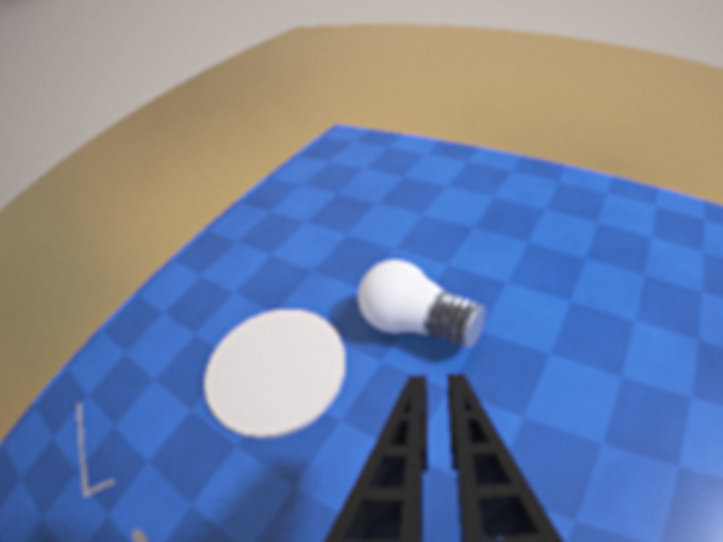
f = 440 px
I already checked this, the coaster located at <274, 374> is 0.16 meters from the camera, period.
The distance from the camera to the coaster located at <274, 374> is 0.16 meters.
